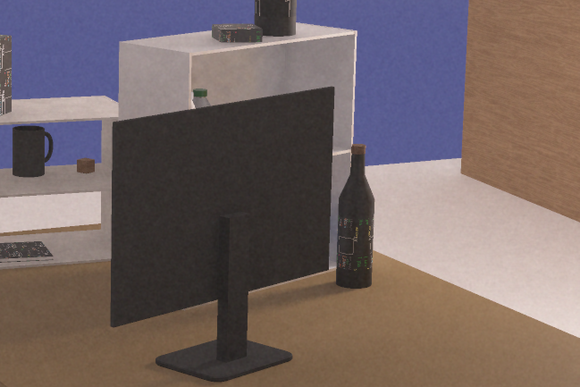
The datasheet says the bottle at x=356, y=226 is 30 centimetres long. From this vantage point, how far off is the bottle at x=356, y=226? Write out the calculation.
Actual size ~ 30.0 cm (given)
Edges: (353, 288), (358, 144)
Apparent size = sqrt((358 - 353)**2 + (288 - 144)**2) = 144 px
Focal length ~ 1980 px
Distance from the camera = focal length * actual size / apparent size = 1980 * 30.0 / 144 = 412.5 cm
